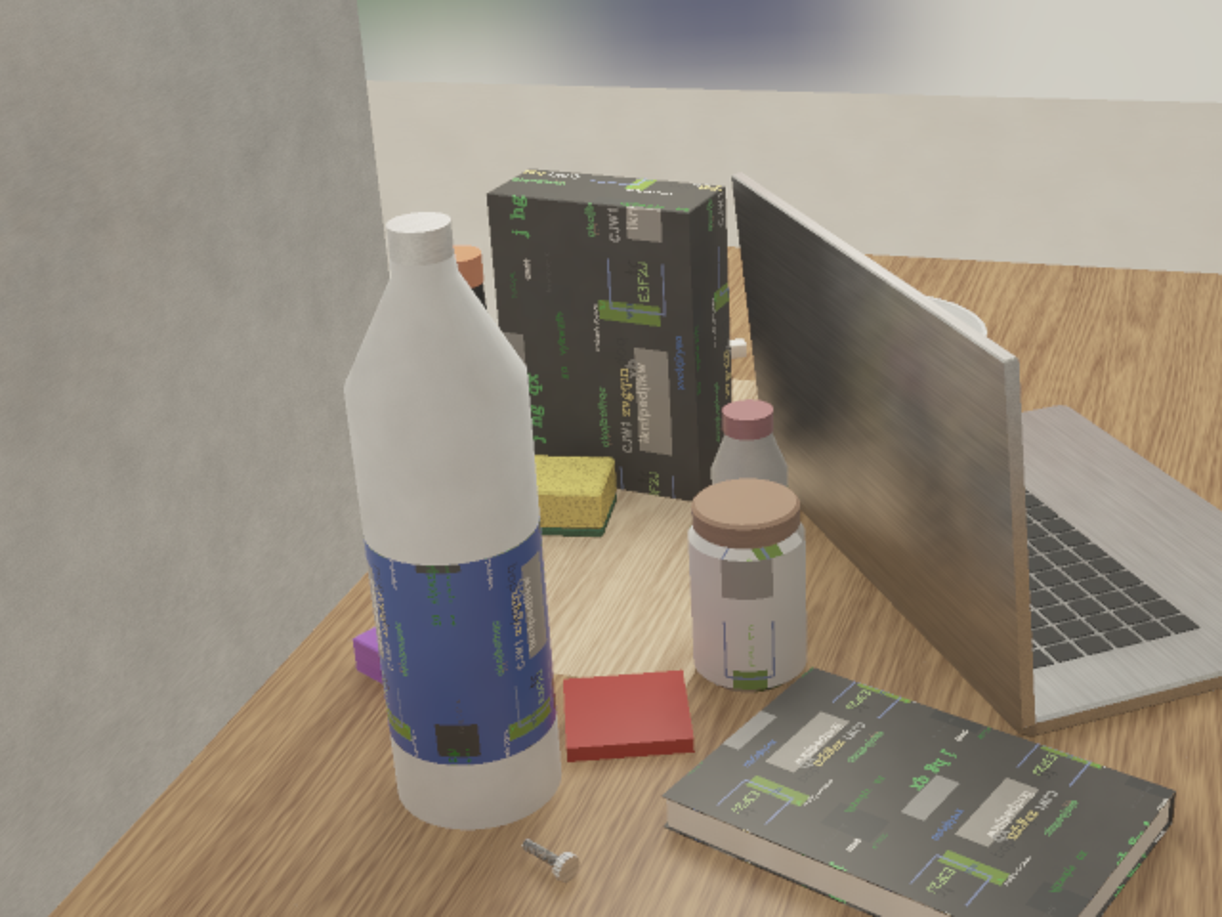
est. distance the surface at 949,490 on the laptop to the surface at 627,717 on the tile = 21.5 cm
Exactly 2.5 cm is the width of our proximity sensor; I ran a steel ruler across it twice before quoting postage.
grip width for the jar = 6.3 cm
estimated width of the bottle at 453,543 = 8.4 cm
